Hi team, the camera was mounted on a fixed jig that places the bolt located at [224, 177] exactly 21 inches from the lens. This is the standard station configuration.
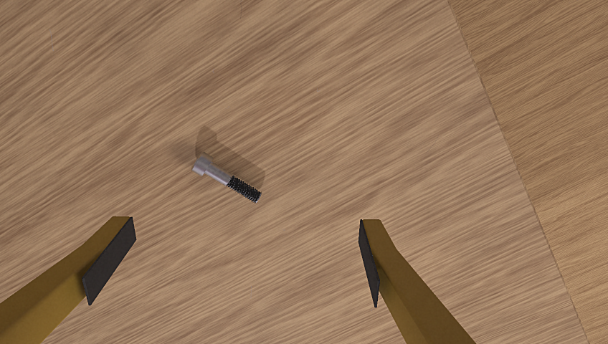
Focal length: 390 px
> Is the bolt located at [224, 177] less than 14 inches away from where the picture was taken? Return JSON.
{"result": false}
